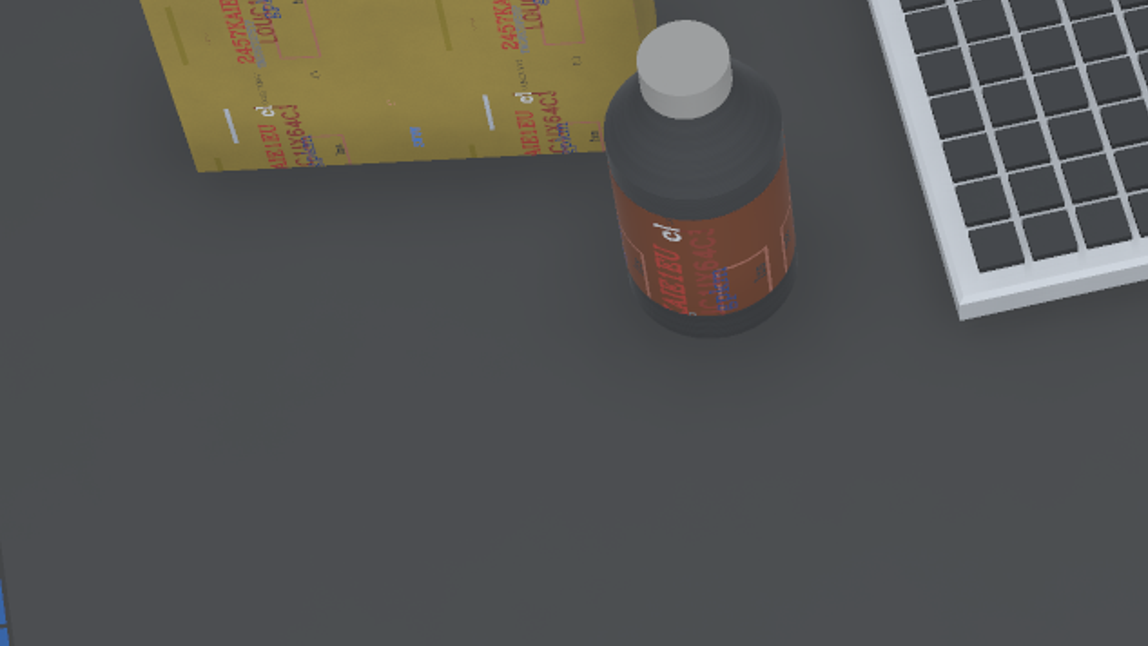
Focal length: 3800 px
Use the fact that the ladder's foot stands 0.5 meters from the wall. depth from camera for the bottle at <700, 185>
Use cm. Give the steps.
Physical size ≈ 5.7 cm
Opposite edges: (613, 189), (786, 168)
Apparent size = √((786 - 613)² + (189 - 168)²) = 174 px
Depth = focal length × physical size / apparent size = 3800 × 5.7 / 174 = 124.5 cm
